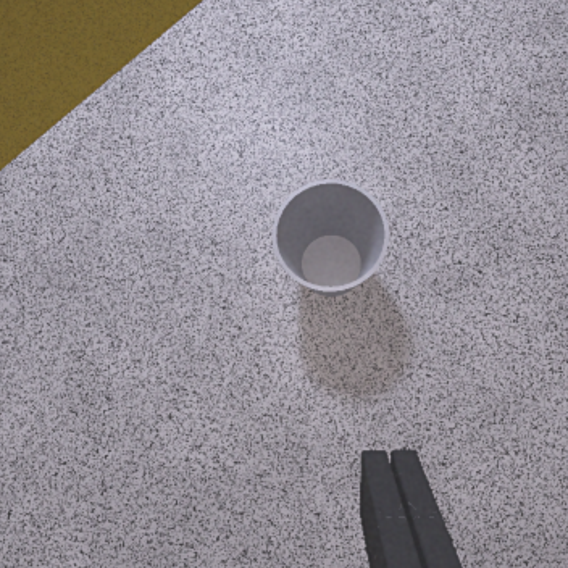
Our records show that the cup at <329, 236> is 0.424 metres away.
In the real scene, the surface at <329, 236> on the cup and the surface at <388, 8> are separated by 0.231 metres, point to point.
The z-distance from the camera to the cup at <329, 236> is 0.424 metres.
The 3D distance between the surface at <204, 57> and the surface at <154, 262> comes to 0.203 metres.
